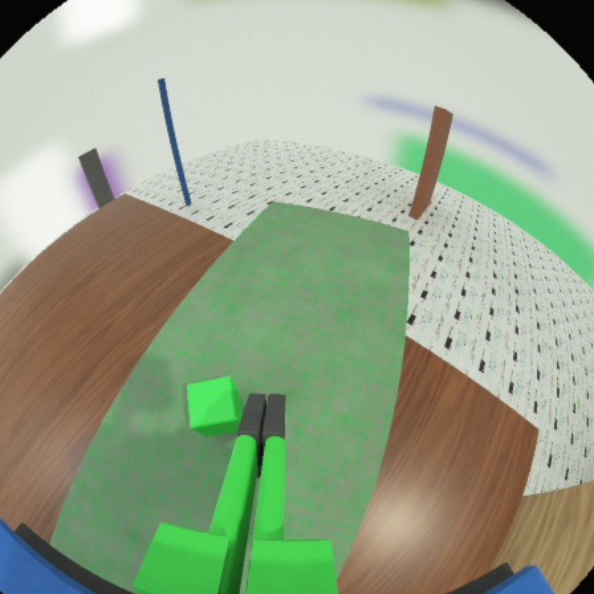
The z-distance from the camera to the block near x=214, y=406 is 15 cm.
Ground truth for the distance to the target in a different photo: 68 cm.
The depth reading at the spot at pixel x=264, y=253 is 31 cm.
